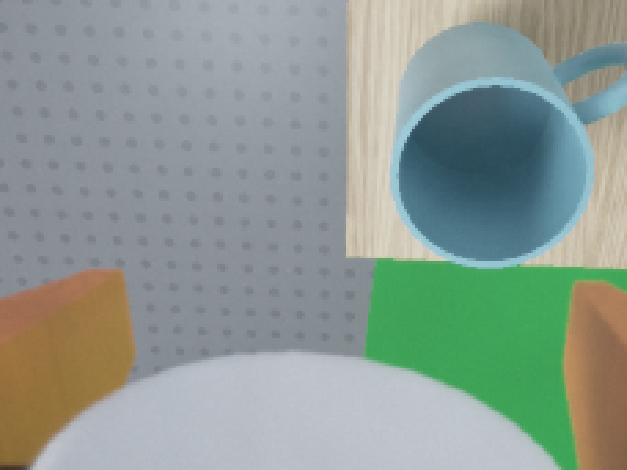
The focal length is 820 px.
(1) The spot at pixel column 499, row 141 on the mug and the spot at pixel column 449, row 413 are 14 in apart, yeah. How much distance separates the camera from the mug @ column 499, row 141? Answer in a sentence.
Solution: It's 16.2 in away.
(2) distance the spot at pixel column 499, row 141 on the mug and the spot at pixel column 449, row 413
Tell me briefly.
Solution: Straight line: 14 in.
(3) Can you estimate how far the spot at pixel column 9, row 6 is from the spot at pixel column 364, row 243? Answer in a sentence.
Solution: I get 32.3 in.
